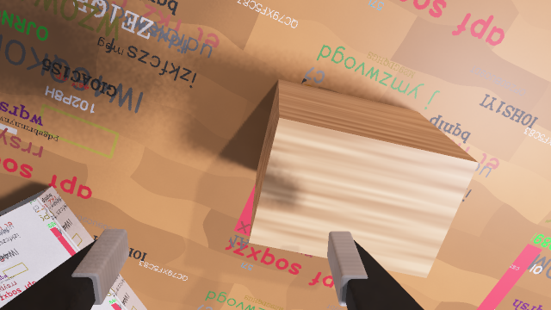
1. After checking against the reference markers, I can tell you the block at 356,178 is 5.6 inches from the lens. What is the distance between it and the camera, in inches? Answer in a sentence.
It's 5.6 inches.
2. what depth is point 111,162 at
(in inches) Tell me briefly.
8.3 inches from the camera.
